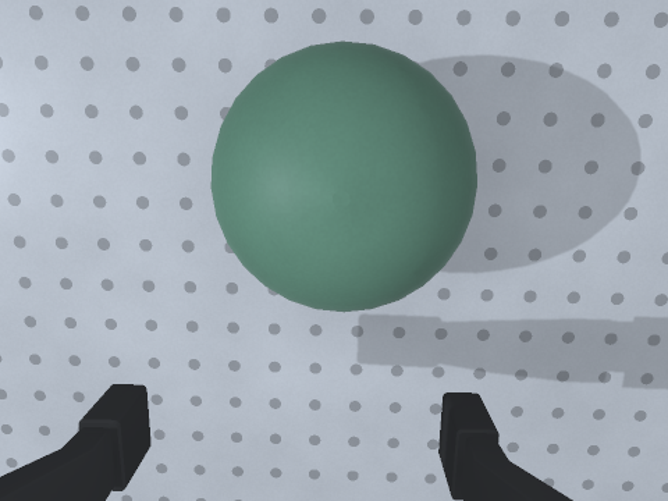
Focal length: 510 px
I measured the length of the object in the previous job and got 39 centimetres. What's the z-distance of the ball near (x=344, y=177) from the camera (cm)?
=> 9.5
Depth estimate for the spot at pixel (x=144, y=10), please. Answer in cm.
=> 14.9
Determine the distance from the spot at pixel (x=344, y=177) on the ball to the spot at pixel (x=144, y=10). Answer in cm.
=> 9.7
